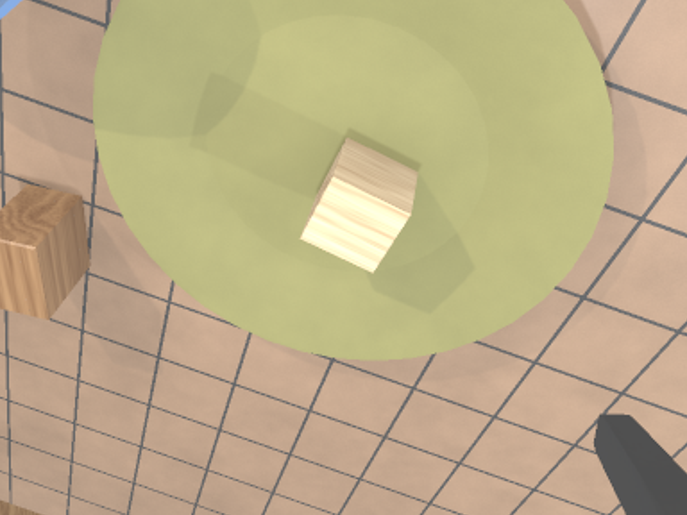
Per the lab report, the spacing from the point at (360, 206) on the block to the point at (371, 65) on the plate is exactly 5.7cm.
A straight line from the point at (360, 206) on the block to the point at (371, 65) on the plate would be 5.7cm long.
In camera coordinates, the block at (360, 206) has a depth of 27.2cm.
